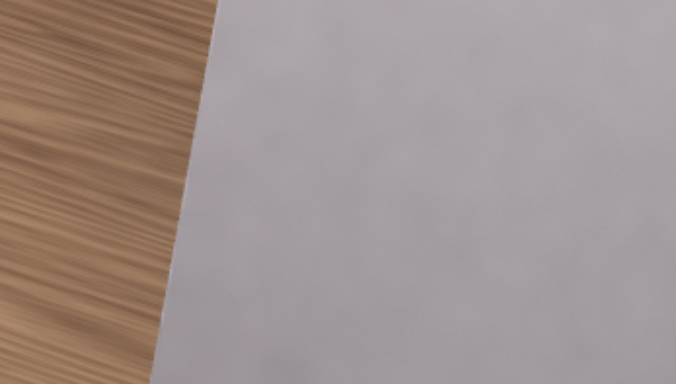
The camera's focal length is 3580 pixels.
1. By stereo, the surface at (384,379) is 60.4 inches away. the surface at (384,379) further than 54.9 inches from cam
Yep.
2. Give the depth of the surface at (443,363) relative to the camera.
59.8 inches.
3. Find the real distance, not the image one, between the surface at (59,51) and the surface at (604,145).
32 inches.
